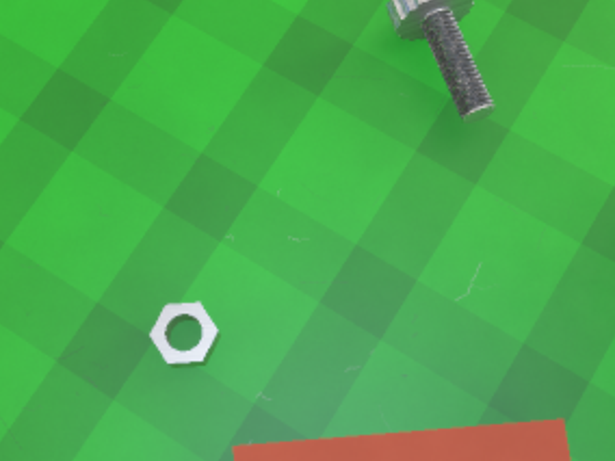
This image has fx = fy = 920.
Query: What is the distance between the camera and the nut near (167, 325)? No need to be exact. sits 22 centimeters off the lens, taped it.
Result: 22 centimeters
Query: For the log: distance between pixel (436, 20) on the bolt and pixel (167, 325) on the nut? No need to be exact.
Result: 10 centimeters
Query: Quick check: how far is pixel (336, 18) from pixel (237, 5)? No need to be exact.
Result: 3 centimeters
